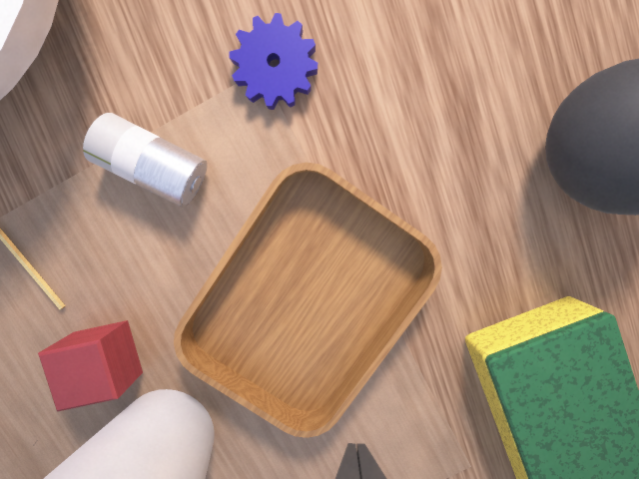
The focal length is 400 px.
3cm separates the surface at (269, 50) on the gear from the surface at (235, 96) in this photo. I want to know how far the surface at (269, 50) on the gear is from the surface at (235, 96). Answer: 3cm
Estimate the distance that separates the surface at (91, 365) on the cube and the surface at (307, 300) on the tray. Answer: 11cm
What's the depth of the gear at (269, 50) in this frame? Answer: 20cm
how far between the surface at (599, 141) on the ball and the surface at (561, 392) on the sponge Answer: 12cm
